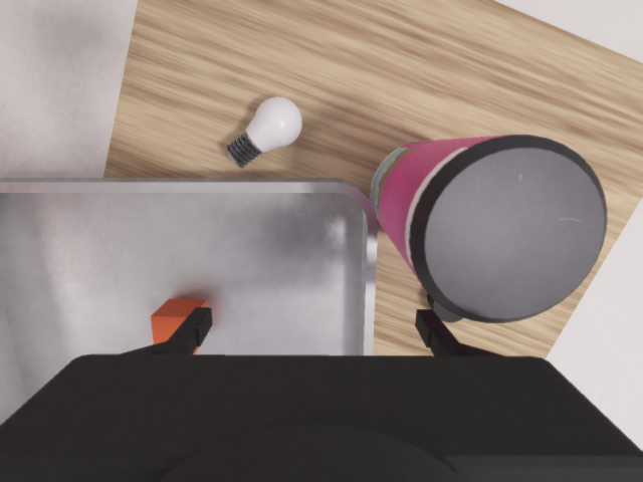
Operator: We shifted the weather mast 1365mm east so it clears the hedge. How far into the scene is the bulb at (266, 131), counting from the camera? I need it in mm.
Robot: 200mm
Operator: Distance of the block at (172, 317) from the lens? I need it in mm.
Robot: 227mm
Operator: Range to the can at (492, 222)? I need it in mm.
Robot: 114mm
